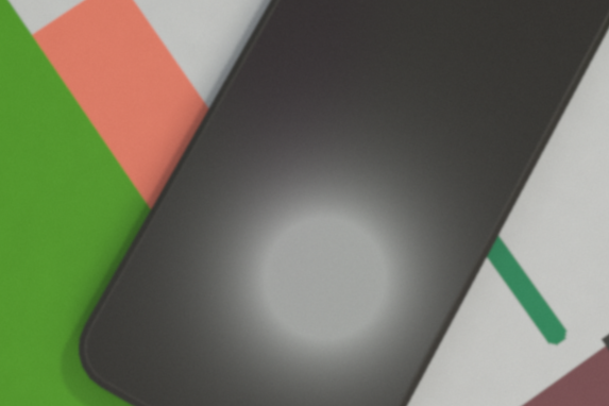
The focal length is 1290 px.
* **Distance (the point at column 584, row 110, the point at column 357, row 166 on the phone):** 5.5 cm.
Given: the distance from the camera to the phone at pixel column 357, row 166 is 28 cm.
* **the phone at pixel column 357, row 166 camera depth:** 28 cm.
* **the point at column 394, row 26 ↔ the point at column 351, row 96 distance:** 1.8 cm.
